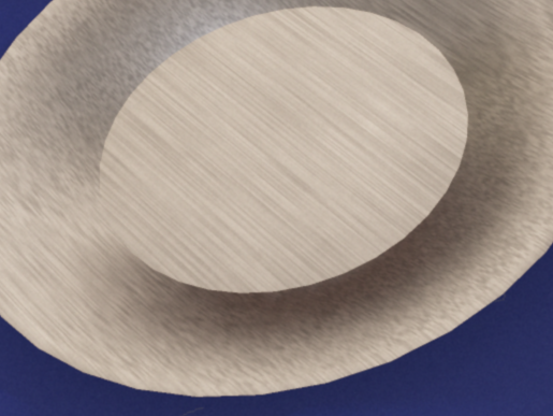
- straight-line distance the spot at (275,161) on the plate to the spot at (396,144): 4.1 cm
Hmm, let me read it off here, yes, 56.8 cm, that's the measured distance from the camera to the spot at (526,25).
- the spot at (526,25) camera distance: 56.8 cm
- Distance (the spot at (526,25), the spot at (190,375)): 16.8 cm
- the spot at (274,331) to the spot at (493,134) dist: 9.9 cm
